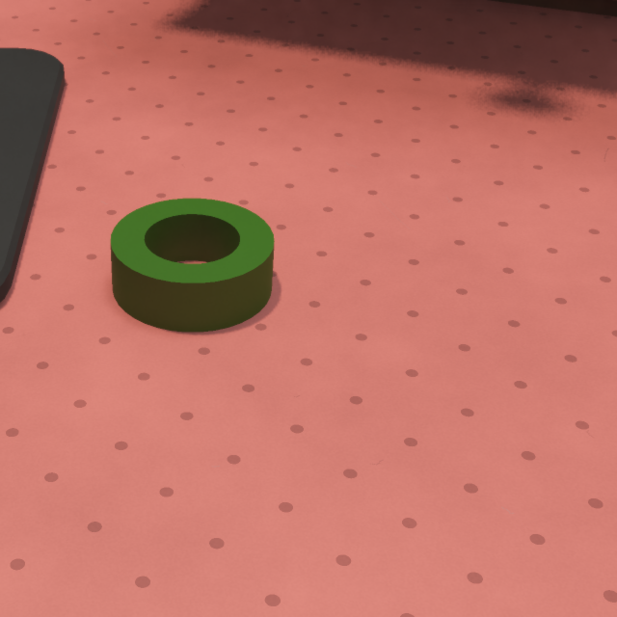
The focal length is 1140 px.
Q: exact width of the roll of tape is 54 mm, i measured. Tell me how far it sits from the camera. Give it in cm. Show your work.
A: Physical span: about 5.4 cm (your figure)
Endpoints: (111, 265), (272, 265)
Apparent span = 272 - 111 = 161 px
Distance from the camera = focal length * physical span / apparent span = 1140 * 5.4 / 161 = 38.2 cm
